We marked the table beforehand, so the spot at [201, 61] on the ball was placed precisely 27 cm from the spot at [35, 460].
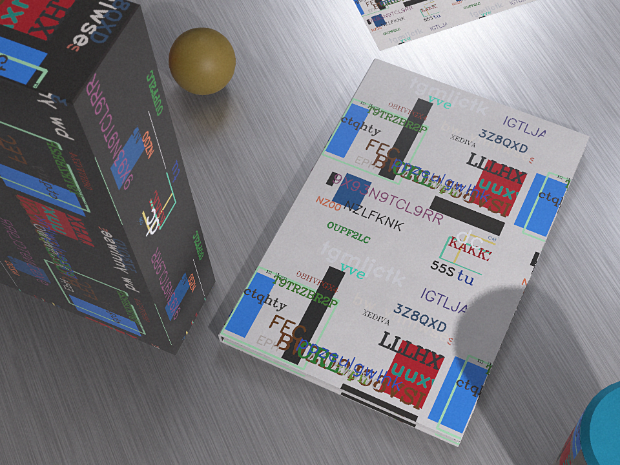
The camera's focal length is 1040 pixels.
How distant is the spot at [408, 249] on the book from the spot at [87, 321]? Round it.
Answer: Roughly 20 cm
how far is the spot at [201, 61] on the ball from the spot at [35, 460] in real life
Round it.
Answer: 27 cm
